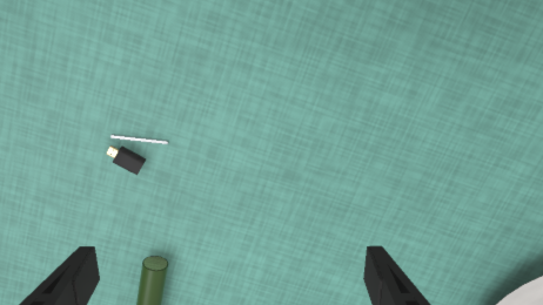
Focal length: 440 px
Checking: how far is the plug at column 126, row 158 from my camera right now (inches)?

13 inches.

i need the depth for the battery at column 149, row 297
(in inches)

14.2 inches.

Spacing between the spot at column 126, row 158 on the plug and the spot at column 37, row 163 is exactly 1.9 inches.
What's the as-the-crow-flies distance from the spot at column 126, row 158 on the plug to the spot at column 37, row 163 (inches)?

1.9 inches.

